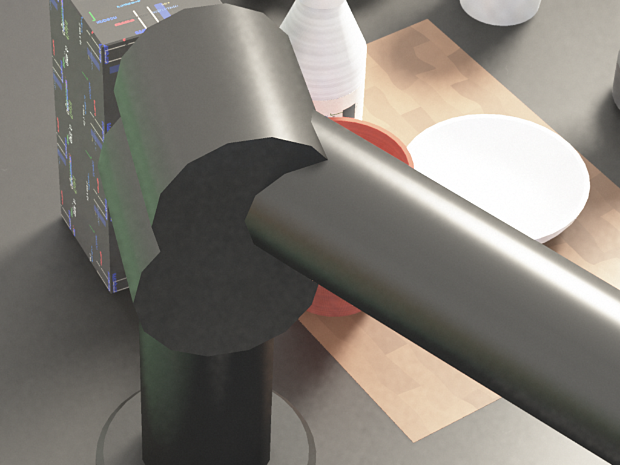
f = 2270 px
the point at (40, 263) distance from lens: 1324 millimetres
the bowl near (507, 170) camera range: 1388 millimetres
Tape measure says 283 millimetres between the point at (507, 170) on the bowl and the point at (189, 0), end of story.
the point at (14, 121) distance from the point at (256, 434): 377 millimetres
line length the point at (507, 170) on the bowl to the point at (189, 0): 283 millimetres
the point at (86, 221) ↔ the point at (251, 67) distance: 338 millimetres
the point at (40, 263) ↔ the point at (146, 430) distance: 218 millimetres
